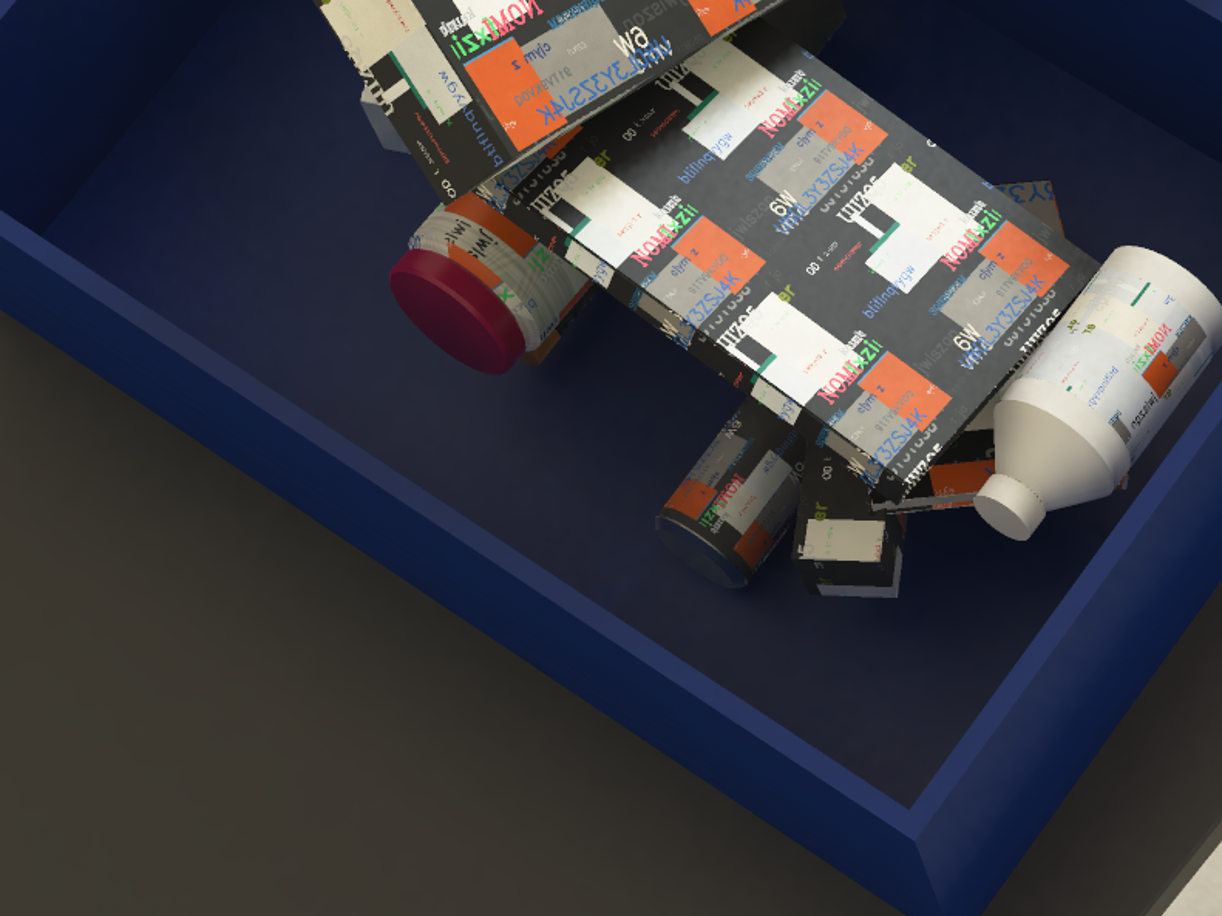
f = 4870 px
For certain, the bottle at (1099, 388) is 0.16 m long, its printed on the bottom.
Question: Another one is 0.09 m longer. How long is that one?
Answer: That comes to 0.25 m.

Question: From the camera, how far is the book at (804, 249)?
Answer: Depth: 2.39 m.

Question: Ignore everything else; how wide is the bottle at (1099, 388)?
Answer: 0.07 m

